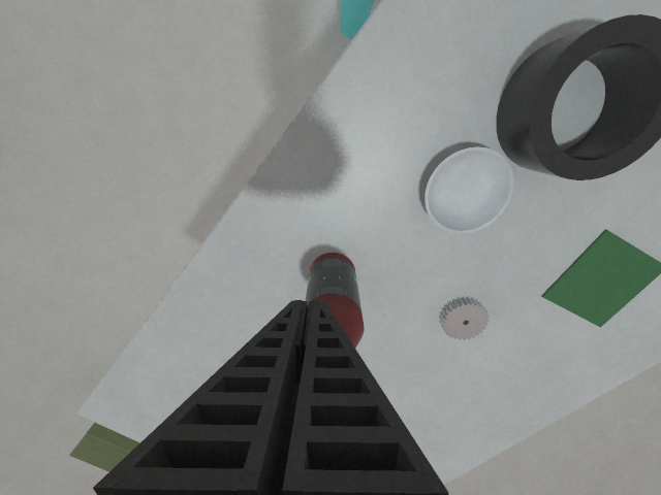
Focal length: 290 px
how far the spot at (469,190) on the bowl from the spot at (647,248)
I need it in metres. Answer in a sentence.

The distance is about 0.211 m.

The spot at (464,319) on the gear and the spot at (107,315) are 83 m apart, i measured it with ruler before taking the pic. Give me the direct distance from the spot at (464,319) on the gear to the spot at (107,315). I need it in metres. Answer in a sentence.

It looks closer to 1.751 m, so I'd double-check that 83 m.

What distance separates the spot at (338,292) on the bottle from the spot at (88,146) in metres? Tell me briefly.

1.403 m or so.

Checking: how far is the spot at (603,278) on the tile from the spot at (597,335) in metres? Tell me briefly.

Around 0.085 m.

